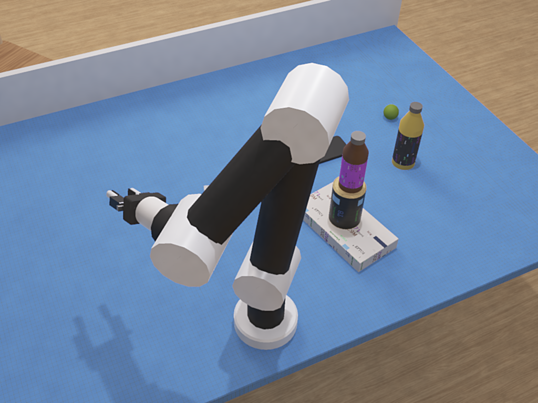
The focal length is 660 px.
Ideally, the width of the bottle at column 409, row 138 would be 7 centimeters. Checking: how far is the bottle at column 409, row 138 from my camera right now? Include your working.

Actual span: about 5.7 cm
Edge pixels: (397, 133), (421, 138)
Span in the image = sqrt((421 - 397)^2 + (138 - 133)^2) = 25 px
Distance from the camera = focal length * actual span / span in the image = 660 * 5.7 / 25 = 150.5 cm
